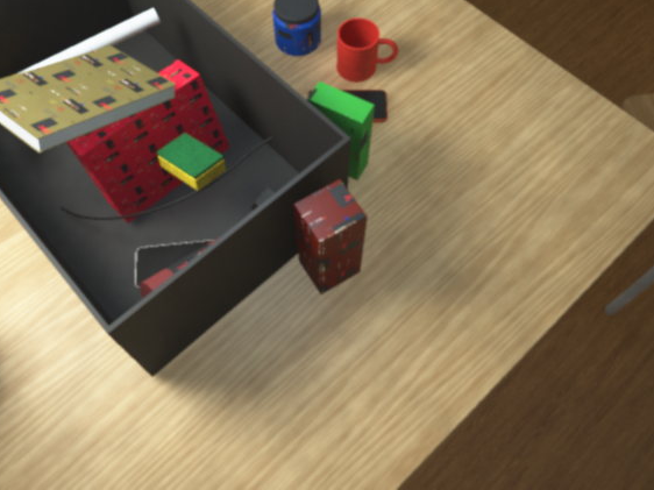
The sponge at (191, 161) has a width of 0.062 m.
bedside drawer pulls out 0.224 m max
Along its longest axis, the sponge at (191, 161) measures 0.09 m.
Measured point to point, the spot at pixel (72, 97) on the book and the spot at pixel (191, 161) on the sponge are 0.187 m apart.
